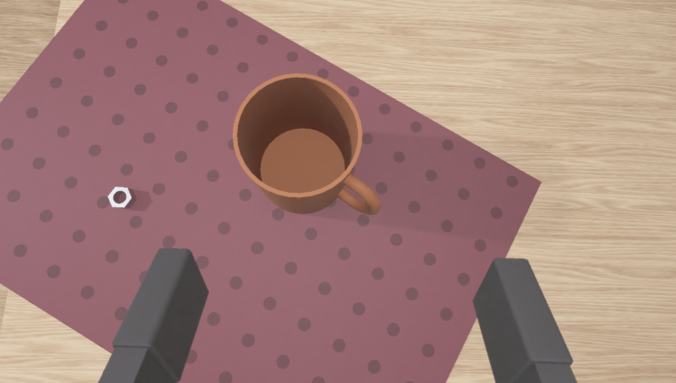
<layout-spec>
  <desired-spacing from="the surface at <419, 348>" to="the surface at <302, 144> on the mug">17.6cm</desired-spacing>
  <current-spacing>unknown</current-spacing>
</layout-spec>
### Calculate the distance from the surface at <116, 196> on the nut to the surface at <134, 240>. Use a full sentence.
As the crow flies, the surface at <116, 196> on the nut to the surface at <134, 240> is 4.7cm.

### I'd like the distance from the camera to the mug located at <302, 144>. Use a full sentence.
The range from the camera to the mug located at <302, 144> is 36.1cm.

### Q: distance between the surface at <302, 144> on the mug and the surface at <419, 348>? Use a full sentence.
A straight line from the surface at <302, 144> on the mug to the surface at <419, 348> would be 22.9cm long.

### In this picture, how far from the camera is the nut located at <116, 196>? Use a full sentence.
The camera sees the nut located at <116, 196> at a depth of 34cm.

